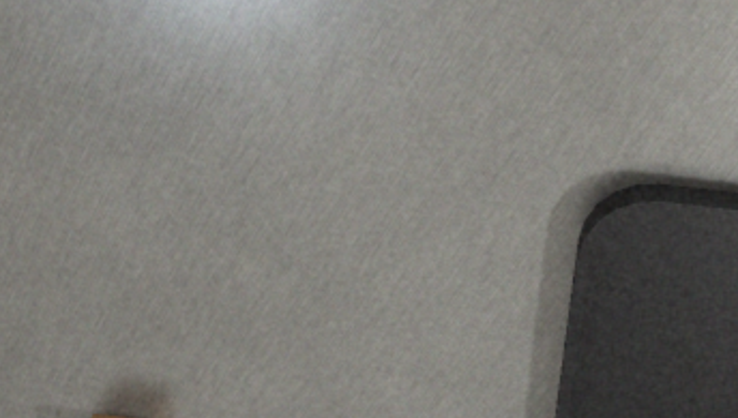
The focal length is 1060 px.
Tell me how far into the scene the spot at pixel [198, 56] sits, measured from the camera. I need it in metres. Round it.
~0.39 meters

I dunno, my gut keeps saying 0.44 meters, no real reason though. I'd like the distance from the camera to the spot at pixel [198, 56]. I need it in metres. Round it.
~0.39 meters

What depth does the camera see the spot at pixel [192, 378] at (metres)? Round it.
~0.45 meters

